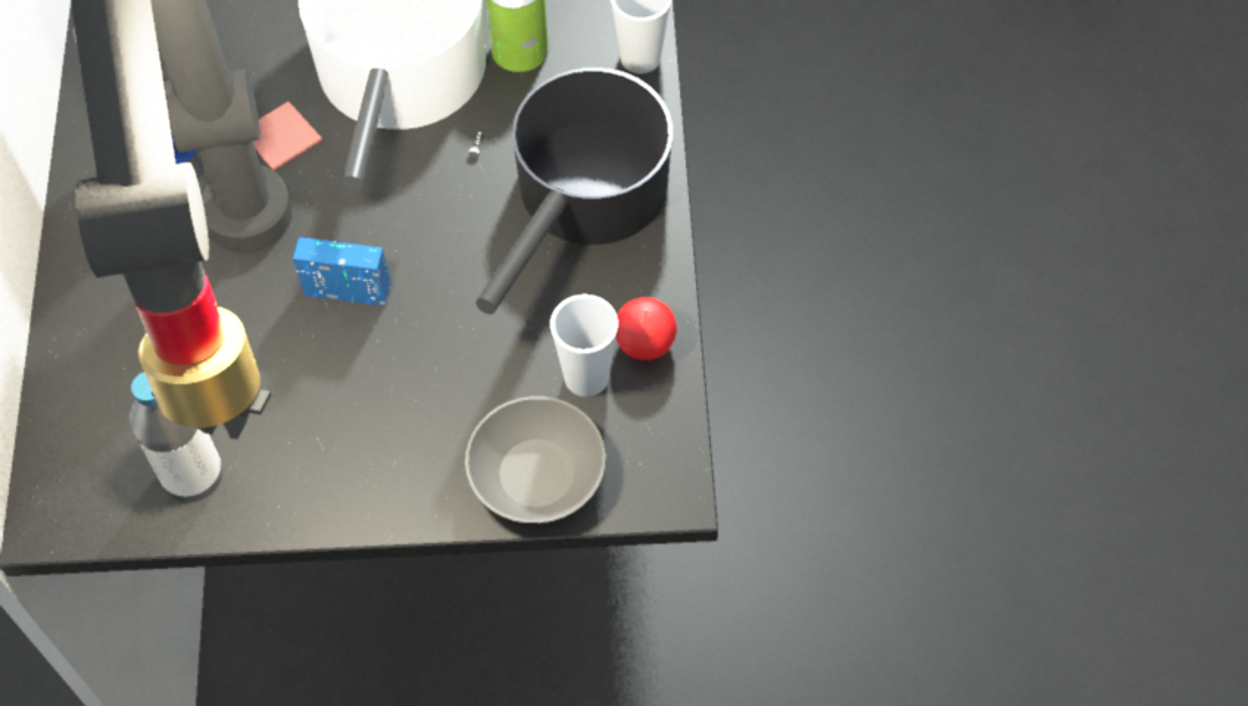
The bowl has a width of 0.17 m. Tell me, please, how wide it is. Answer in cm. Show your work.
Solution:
Actual size = 17.0 cm, as given
Answer: 17.0 cm
